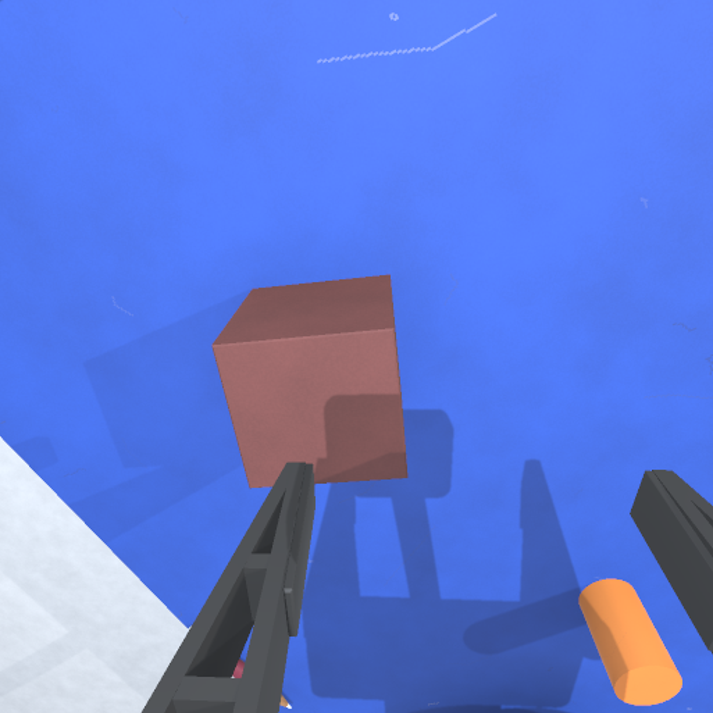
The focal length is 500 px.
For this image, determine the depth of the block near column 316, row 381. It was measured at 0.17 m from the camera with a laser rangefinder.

0.17 m

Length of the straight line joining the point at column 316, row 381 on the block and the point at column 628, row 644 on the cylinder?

Roughly 0.22 m

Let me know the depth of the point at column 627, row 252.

Roughly 0.207 m

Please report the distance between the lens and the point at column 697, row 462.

Roughly 0.25 m

